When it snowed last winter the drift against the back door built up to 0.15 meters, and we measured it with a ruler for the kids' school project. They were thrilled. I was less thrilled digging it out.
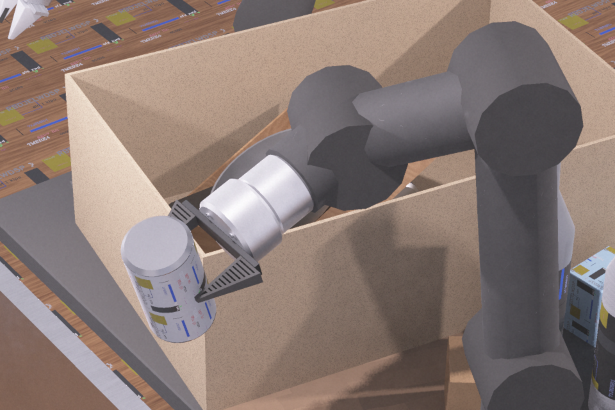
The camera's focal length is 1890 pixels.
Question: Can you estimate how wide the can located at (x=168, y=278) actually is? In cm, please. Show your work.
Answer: Distance from the camera ≈ 171.5 cm
Edges: (135, 292), (202, 266)
Size in the image = √((202 − 135)² + (292 − 266)²) = 72 px
Physical size = distance from the camera × size in the image ÷ focal length = 171.5 × 72 ÷ 1890 = 6.5 cm
